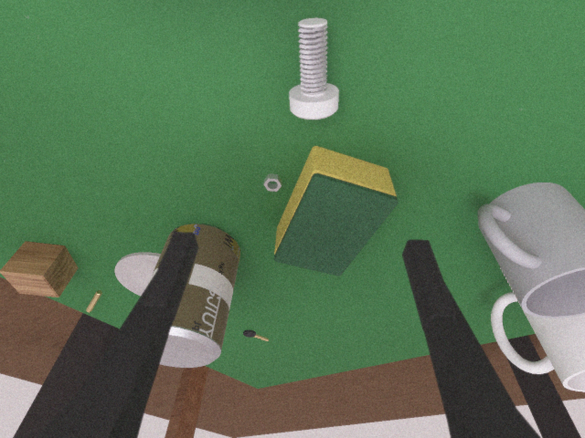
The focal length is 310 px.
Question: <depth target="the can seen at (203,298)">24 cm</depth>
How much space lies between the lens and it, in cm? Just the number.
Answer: 24

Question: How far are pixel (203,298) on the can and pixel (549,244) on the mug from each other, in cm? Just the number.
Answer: 25.1

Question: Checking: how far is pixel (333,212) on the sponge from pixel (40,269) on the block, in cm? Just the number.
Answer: 29.1

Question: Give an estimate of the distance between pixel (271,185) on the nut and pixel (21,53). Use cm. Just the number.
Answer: 17.9

